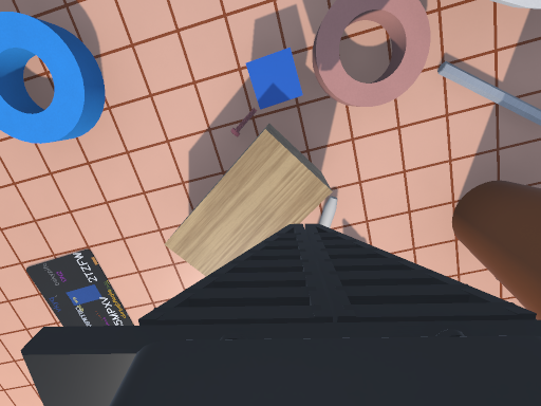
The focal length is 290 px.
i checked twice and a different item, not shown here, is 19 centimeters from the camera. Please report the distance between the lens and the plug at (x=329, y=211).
~18.2 centimeters.

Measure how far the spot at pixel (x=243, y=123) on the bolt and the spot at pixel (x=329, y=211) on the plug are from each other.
~7.4 centimeters.

